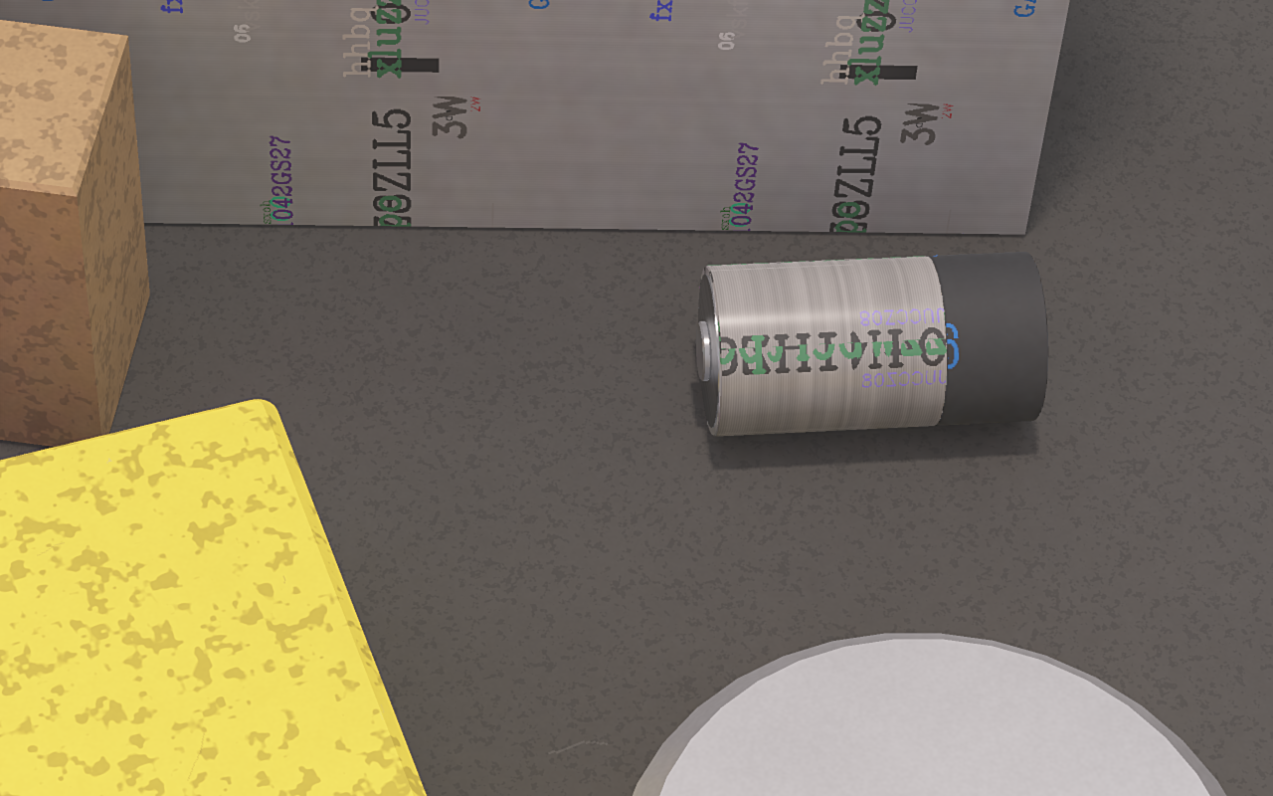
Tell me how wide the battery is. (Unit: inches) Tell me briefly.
It measures about 1 in.
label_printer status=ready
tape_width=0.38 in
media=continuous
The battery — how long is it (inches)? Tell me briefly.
2.1 in.
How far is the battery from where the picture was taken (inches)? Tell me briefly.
The depth is 20.9 in.
